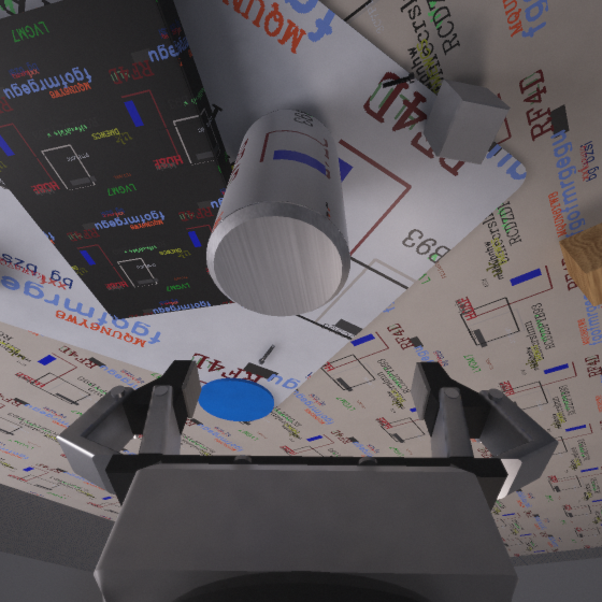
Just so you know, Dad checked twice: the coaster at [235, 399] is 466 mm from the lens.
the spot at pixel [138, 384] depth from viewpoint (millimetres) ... 459
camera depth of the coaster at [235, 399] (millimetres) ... 466
